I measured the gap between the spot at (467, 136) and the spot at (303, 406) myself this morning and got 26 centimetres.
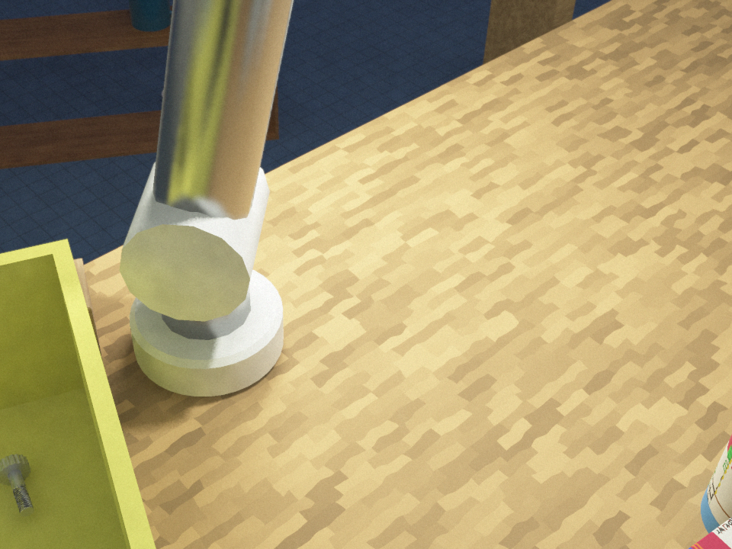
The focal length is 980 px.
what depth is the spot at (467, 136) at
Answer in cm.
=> It's 66.8 centimetres away.
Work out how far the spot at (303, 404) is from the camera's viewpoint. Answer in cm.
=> The depth is 49 centimetres.
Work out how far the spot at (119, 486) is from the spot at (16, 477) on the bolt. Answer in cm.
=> Straight line: 12 centimetres.
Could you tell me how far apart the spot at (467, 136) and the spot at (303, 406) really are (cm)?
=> It's 26 centimetres, as stated.
